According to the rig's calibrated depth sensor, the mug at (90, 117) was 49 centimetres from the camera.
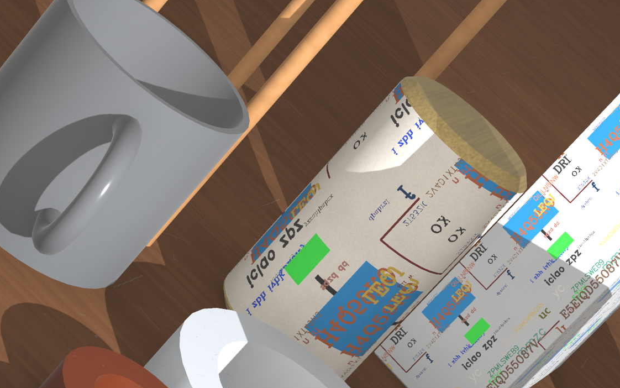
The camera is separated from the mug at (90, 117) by 49 centimetres.
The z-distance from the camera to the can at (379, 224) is 55.3 centimetres.
